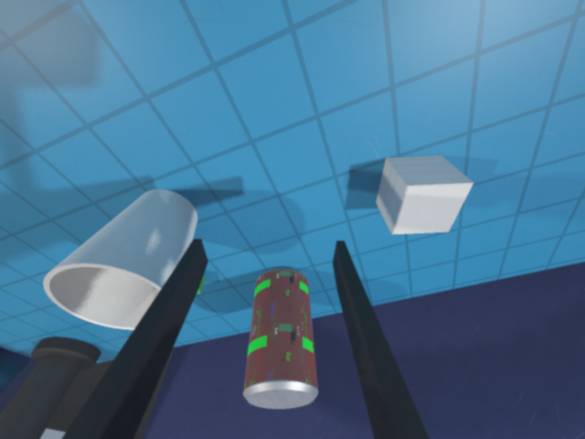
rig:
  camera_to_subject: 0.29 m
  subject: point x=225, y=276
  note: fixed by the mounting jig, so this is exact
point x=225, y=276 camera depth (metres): 0.29
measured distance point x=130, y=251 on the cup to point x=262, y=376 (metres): 0.141
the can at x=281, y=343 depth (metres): 0.211
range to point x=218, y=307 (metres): 0.334
